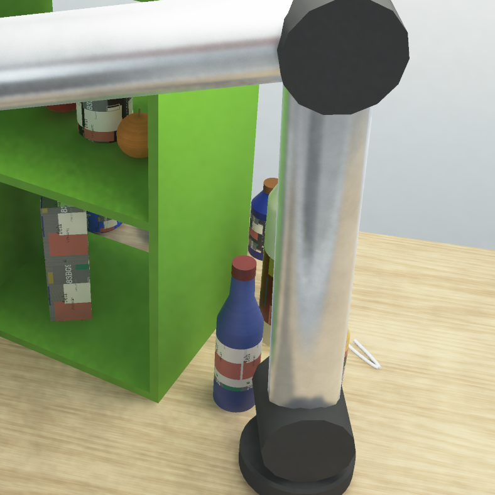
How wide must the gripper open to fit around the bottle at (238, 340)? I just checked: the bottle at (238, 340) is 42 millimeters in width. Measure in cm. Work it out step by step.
True size ≈ 4.2 cm, as given
Answer: 4.2 cm
